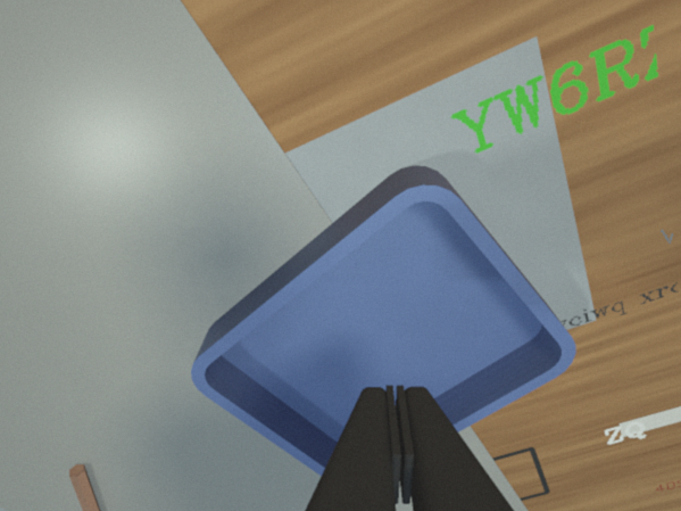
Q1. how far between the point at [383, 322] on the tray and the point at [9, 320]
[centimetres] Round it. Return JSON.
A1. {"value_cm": 16}

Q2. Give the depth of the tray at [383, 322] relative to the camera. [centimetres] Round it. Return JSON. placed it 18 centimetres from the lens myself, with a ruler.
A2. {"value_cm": 18}

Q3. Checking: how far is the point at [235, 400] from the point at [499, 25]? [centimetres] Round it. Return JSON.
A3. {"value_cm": 17}

